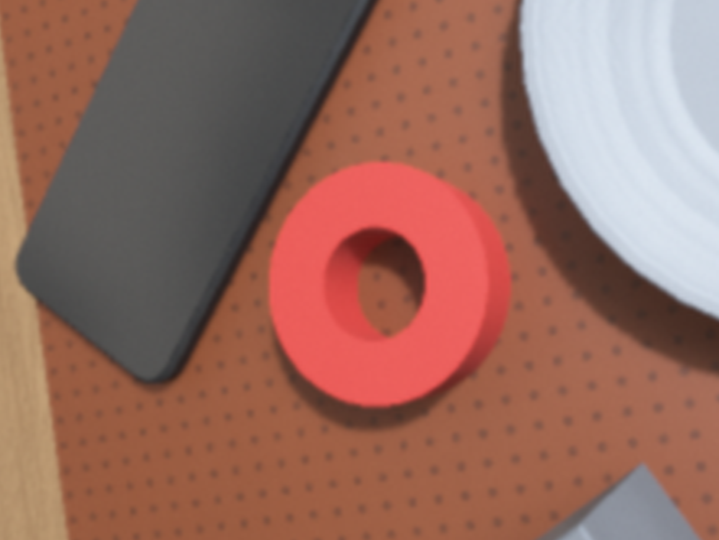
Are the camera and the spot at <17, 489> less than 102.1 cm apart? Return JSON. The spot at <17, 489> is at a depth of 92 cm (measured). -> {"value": true}
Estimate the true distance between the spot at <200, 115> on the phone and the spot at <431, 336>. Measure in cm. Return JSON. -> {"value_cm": 8.3}
